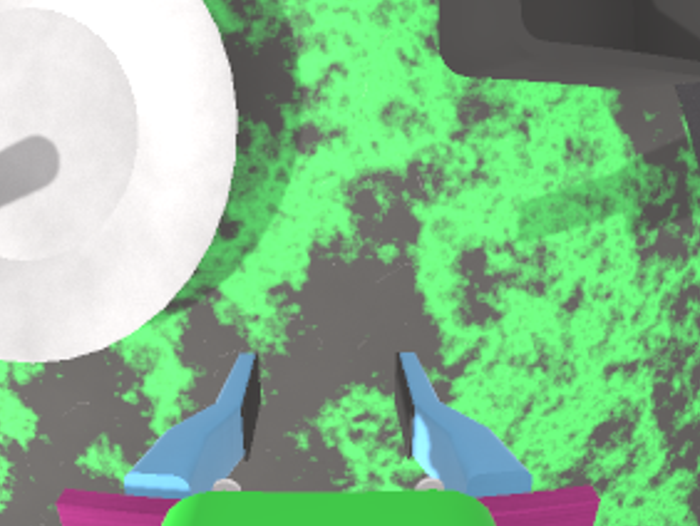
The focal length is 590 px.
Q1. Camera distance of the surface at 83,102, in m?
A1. 0.207 m

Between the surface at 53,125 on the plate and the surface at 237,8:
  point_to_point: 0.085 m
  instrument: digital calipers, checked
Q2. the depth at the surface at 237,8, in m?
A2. 0.21 m

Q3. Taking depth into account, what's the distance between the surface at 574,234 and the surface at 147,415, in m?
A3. 0.201 m

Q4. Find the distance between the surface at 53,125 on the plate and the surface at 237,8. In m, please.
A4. 0.085 m

